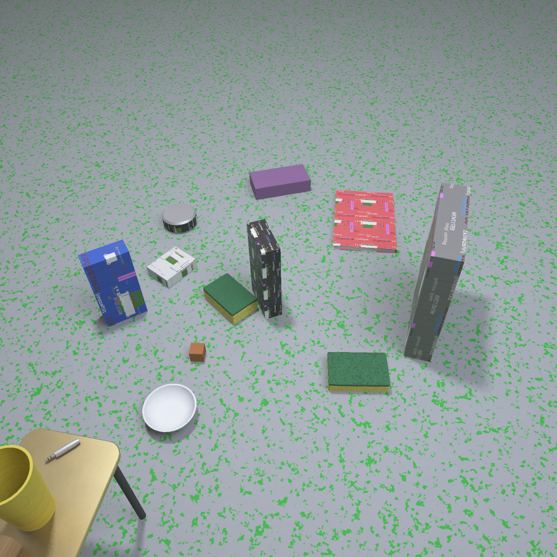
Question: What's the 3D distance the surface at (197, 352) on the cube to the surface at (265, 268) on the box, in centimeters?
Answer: approx. 21.1cm

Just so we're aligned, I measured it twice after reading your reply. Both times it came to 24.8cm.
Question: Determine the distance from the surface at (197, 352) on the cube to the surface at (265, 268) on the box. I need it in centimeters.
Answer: 24.8cm

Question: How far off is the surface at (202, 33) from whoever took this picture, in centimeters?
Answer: approx. 253.9cm

